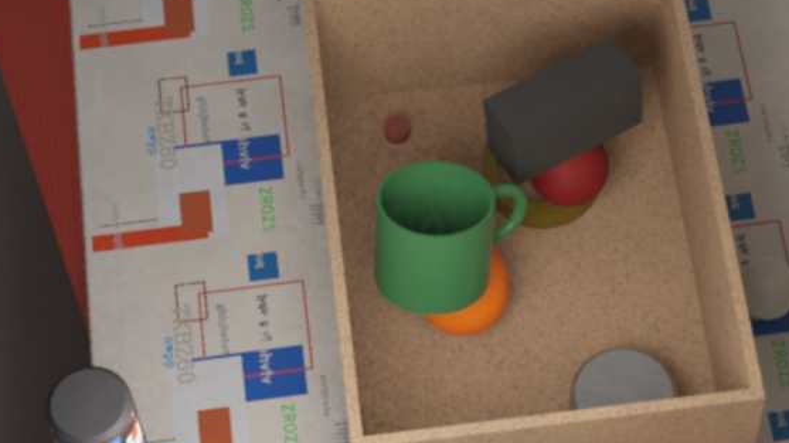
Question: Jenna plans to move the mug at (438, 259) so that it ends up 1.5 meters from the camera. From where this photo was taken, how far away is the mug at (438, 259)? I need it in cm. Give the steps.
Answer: Actual size ≈ 9.4 cm
Opposite edges: (375, 217), (490, 257)
Apparent size = sqrt((490 - 375)^2 + (257 - 217)^2) = 122 px
Focal length ≈ 2440 px
Depth = focal length * actual size / apparent size = 2440 * 9.4 / 122 = 188.0 cm
